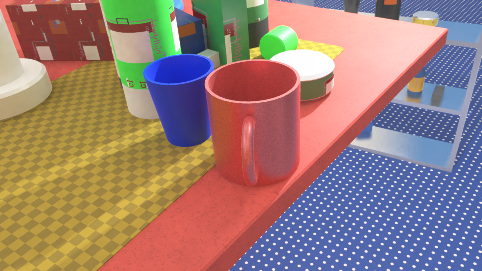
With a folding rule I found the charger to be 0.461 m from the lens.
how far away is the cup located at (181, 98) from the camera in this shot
0.326 m.
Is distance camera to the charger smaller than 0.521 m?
Yes.
